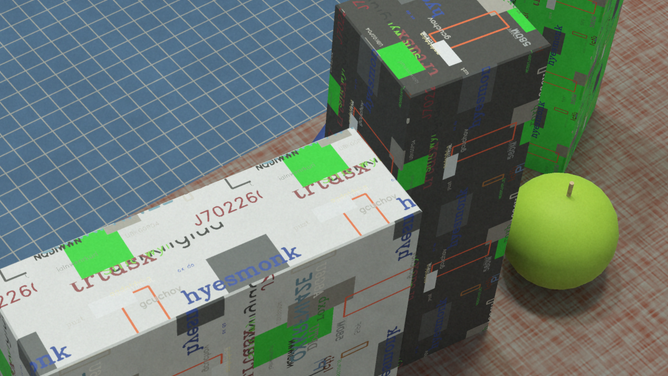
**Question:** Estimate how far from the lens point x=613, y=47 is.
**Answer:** The camera is 1002 mm from point x=613, y=47.

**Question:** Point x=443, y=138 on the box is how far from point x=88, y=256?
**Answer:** My estimate is 177 mm.

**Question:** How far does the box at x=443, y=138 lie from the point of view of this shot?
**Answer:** Approximately 695 mm.

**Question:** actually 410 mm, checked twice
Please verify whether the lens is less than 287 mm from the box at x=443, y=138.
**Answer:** Nope

